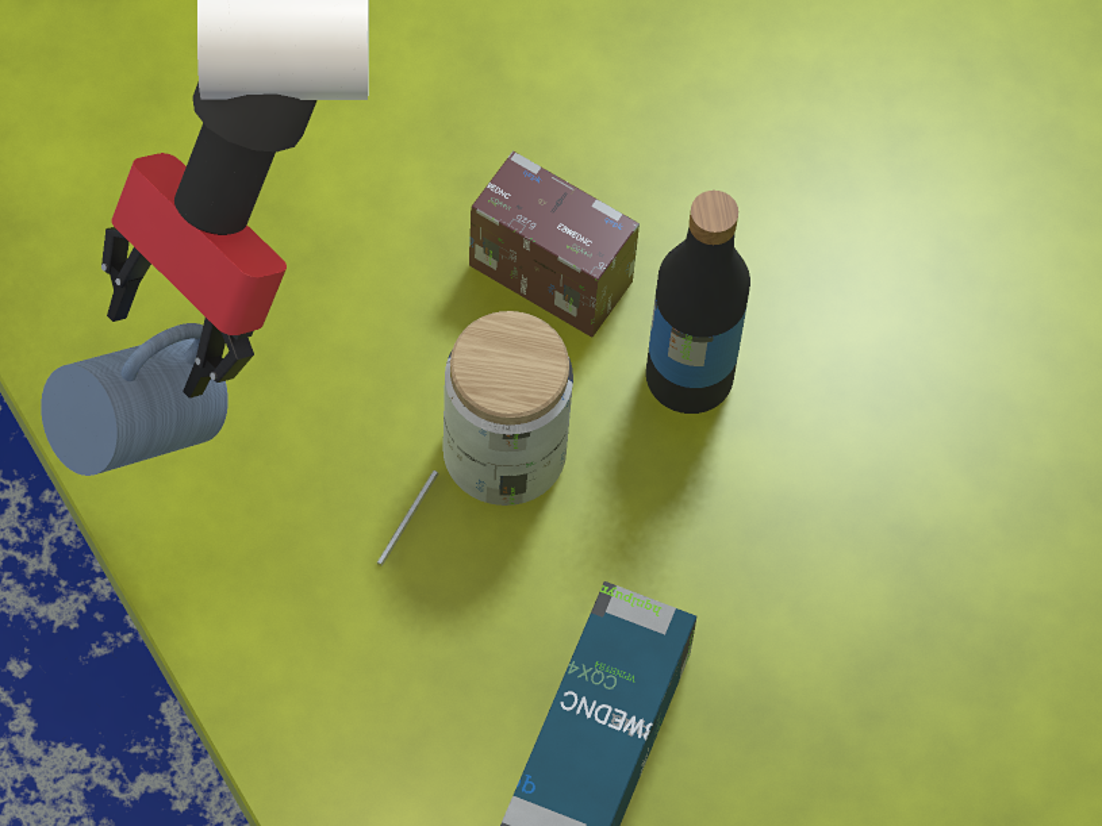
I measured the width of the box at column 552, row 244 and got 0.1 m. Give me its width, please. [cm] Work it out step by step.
Physical size ≈ 10.0 cm (as stated)
There's nothing to calculate: the width is 10.0 cm.
